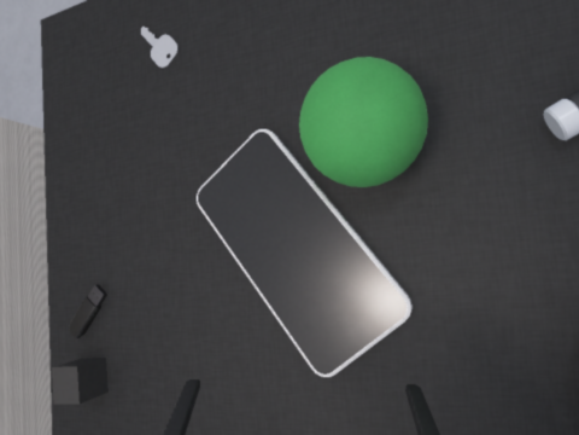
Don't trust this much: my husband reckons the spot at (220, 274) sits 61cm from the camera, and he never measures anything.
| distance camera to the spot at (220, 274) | 29cm |
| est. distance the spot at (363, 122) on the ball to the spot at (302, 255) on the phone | 10cm |
